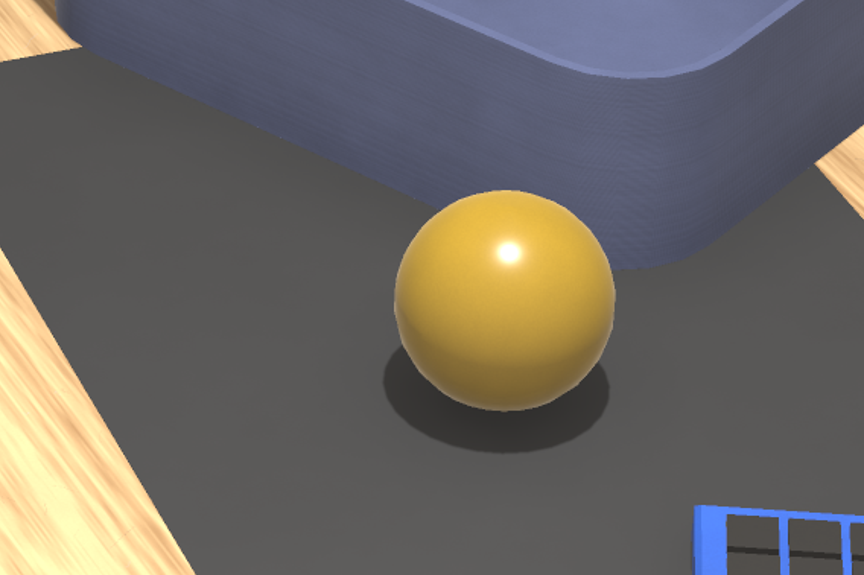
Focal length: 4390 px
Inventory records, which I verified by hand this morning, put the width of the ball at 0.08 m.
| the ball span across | 0.08 m |
